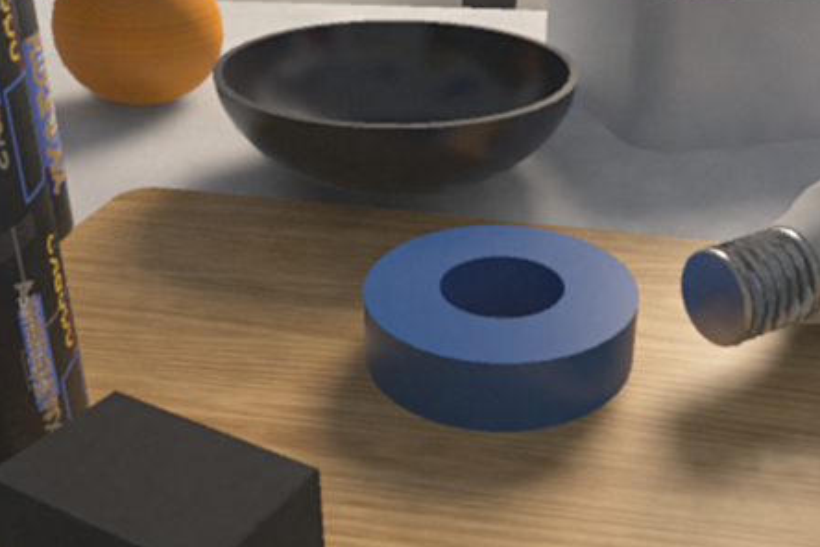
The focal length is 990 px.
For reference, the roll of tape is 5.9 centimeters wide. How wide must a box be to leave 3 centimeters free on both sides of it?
11.9 centimeters
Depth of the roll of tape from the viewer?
20.3 centimeters
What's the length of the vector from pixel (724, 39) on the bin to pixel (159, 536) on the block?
26.3 centimeters
